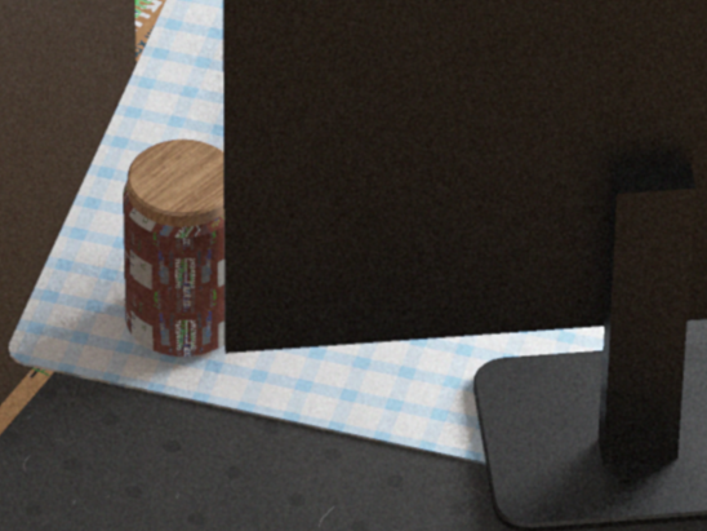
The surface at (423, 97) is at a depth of 4.4 m.
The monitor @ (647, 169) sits 4.5 m from the camera.
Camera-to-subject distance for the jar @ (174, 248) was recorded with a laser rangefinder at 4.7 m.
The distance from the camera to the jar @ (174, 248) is 4.7 m.
